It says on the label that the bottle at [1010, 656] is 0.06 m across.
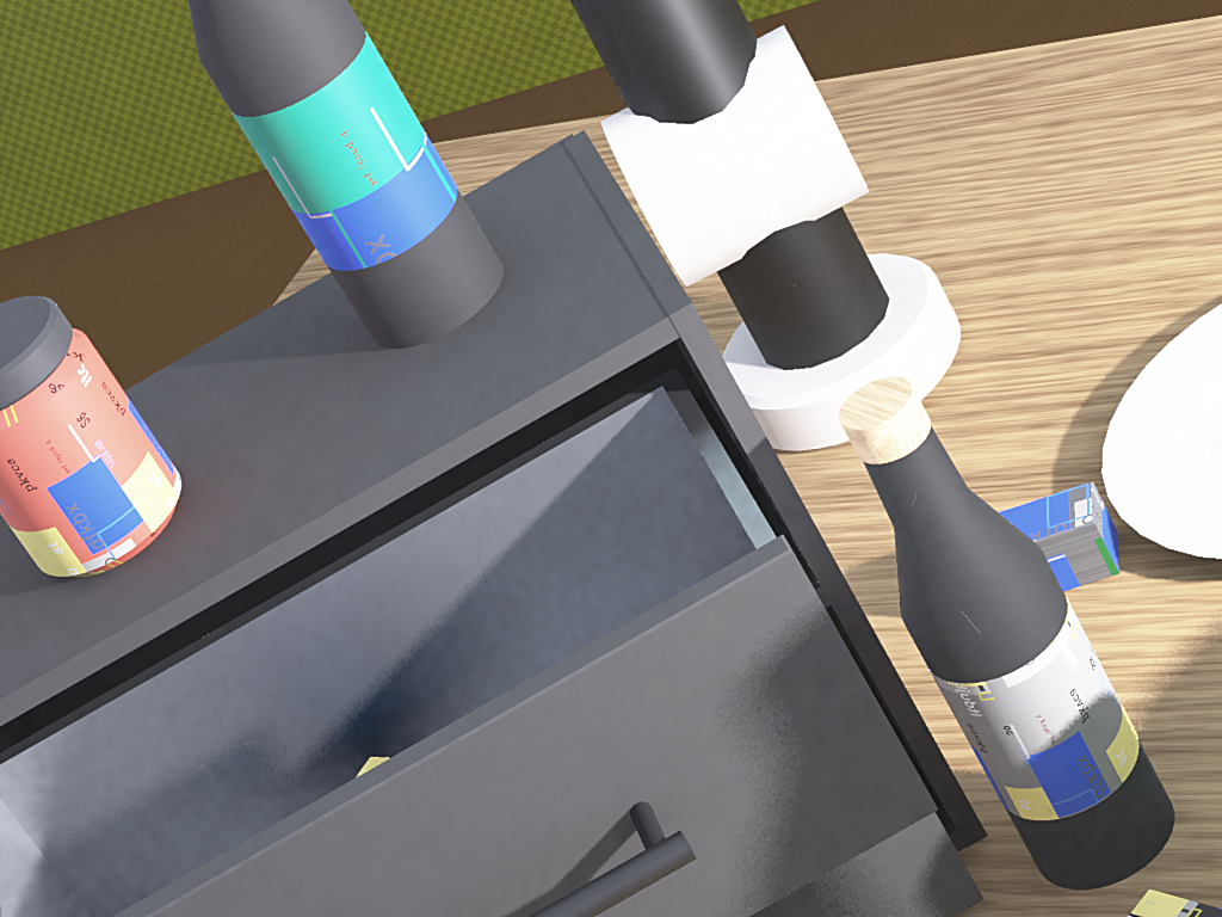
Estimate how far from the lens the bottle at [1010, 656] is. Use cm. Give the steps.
True size ≈ 6.0 cm, as given
Endpoints: (928, 666), (1065, 594)
Size in the image = √((1065 - 928)² + (666 - 594)²) = 155 px
Focal length ≈ 3400 px
Distance from the camera = focal length · true size / size in the image = 3400 · 6.0 / 155 = 131.6 cm
